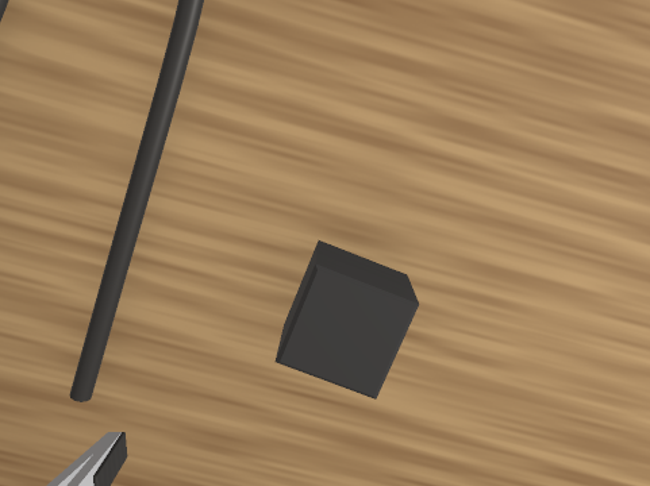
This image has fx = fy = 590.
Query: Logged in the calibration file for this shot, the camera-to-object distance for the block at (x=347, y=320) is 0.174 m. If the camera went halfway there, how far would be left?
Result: 0.087 m
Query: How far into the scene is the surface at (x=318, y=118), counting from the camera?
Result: 0.193 m
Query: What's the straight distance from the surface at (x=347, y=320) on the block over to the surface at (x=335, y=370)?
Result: 0.016 m
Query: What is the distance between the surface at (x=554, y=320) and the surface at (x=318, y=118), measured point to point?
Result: 0.11 m
